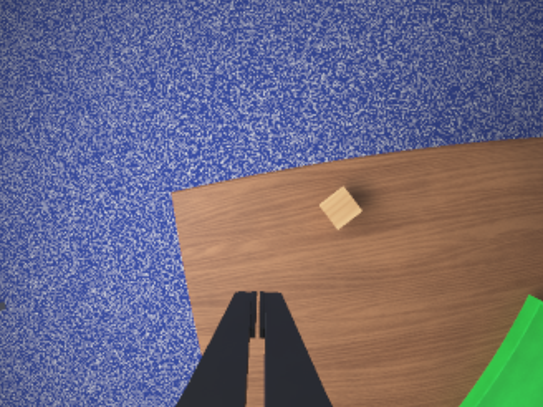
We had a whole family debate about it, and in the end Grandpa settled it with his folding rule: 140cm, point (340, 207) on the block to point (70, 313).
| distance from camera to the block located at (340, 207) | 24cm. |
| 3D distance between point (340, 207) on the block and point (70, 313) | 140cm. |
